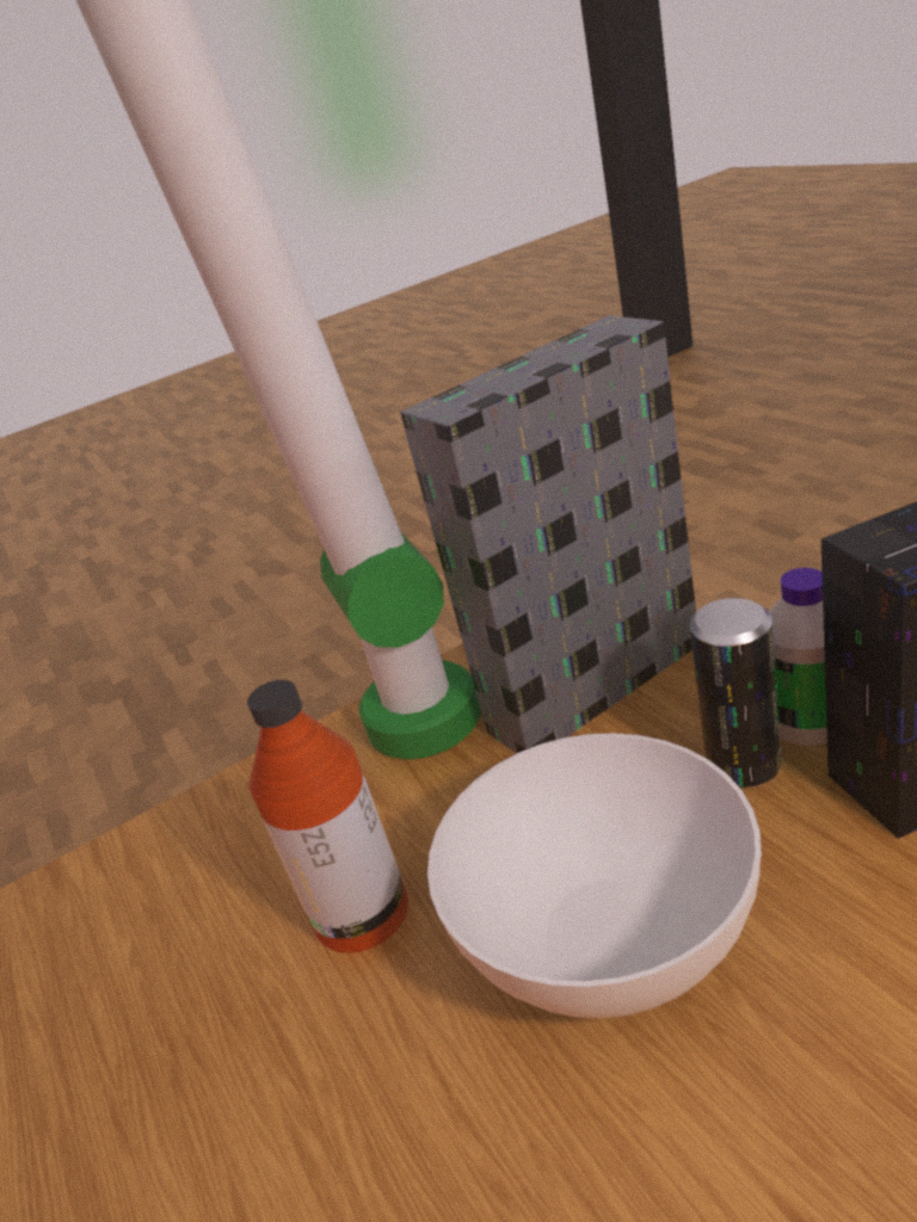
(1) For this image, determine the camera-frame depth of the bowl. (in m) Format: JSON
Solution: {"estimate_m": 0.635}
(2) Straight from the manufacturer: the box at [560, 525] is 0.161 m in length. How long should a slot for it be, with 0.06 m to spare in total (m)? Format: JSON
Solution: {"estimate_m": 0.221}
